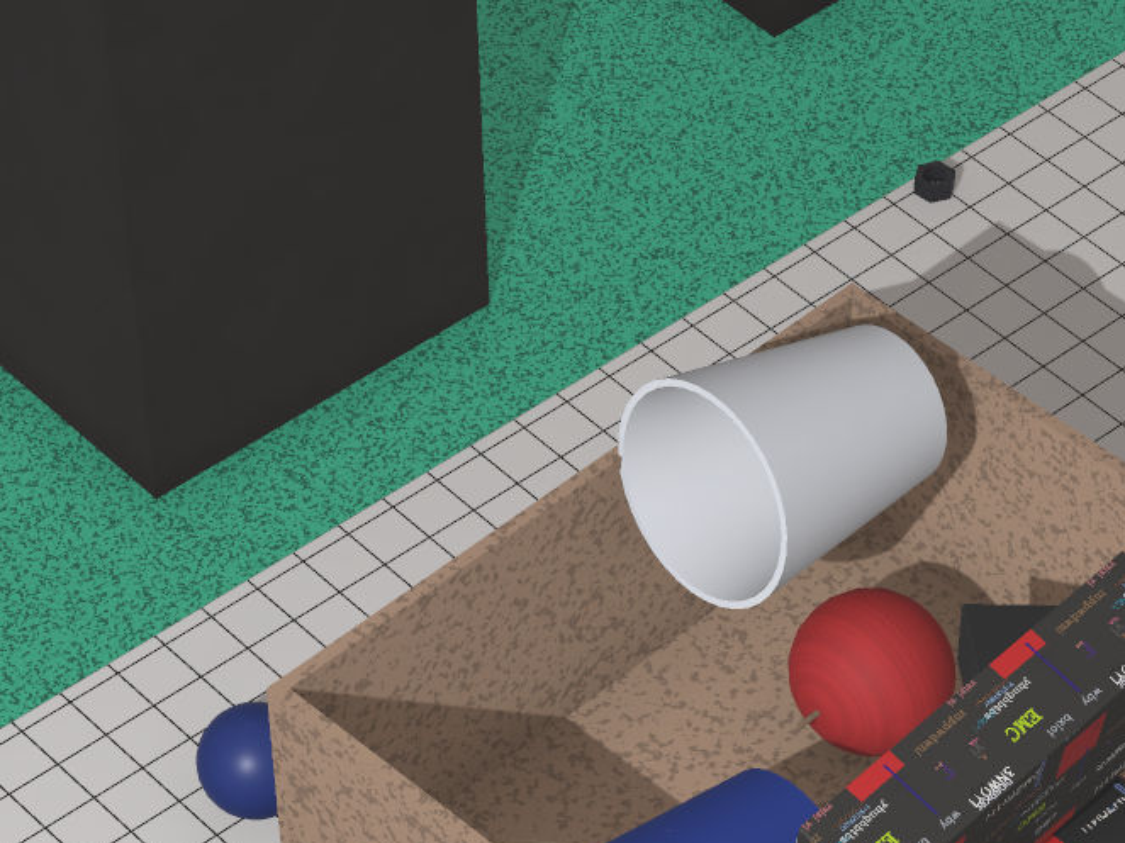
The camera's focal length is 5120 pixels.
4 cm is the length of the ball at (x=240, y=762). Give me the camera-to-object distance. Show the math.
Actual size = 4.0 cm (your figure)
Opposite edges: (229, 707), (239, 817)
Size in pixels = √((239 - 229)² + (817 - 707)²) = 110 px
Distance = focal length · actual size / size in pixels = 5120 · 4.0 / 110 = 186.2 cm
